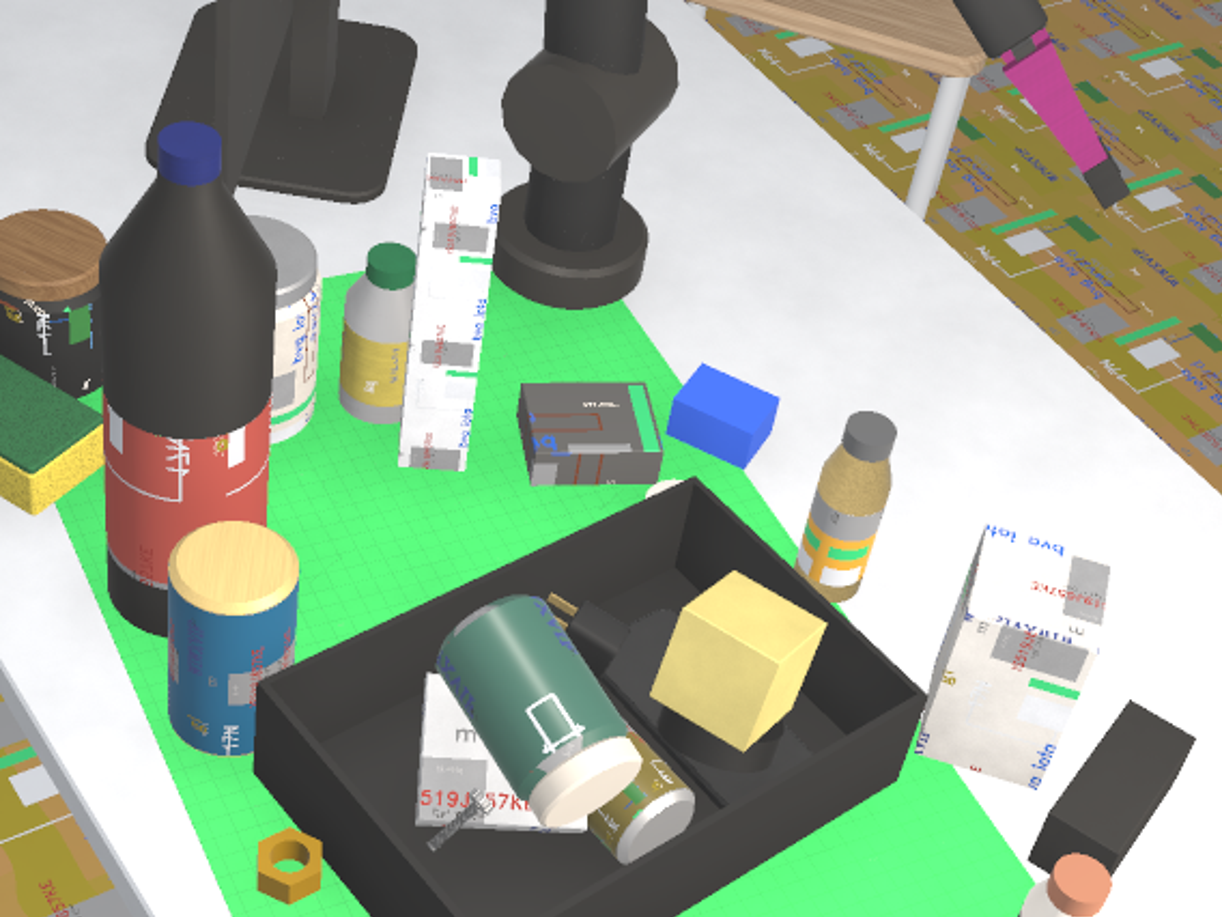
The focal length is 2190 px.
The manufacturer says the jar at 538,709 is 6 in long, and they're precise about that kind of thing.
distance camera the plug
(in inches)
It's 60 in away.
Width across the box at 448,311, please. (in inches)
2 in wide.
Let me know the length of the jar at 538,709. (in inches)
It's 6 in long.
